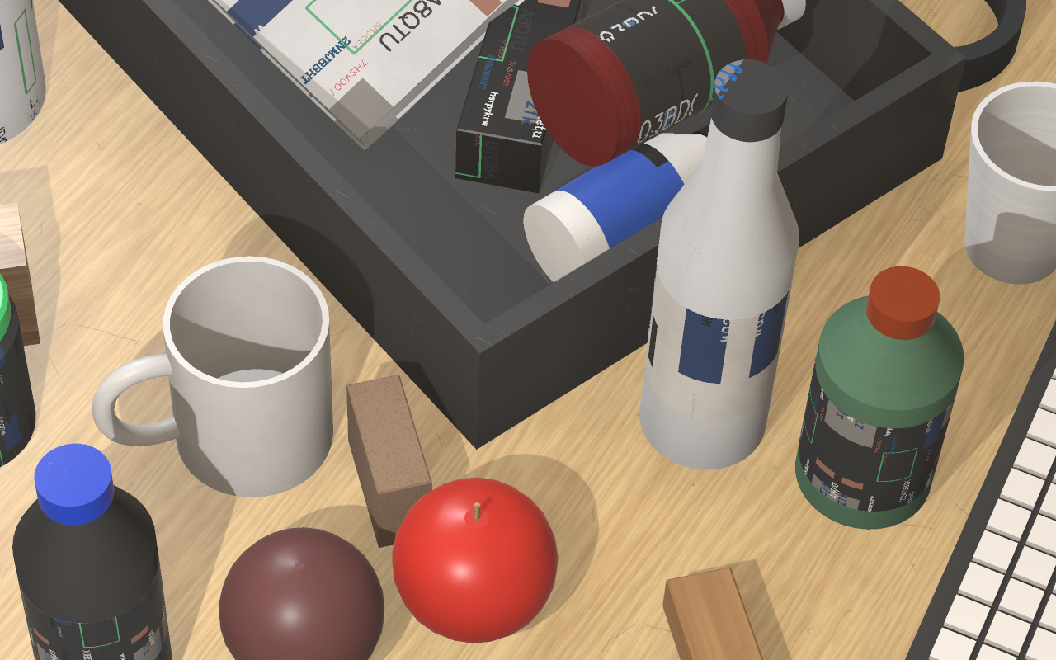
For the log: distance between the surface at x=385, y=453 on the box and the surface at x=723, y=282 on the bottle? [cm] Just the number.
17.3
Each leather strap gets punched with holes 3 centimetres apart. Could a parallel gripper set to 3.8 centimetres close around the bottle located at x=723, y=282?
Nope
